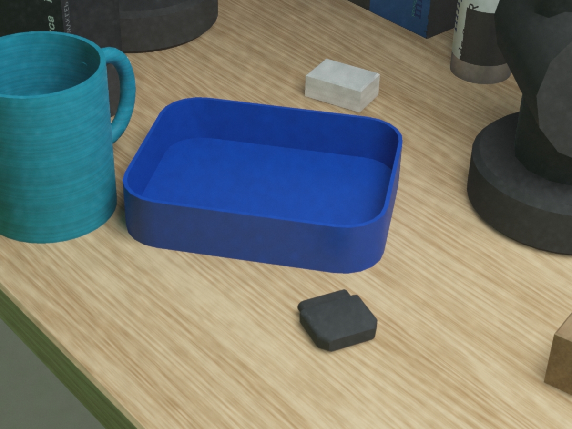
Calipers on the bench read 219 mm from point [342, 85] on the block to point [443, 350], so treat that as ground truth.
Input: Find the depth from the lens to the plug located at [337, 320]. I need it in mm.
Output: 503 mm from the camera.
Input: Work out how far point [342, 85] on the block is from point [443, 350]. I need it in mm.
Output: 219 mm
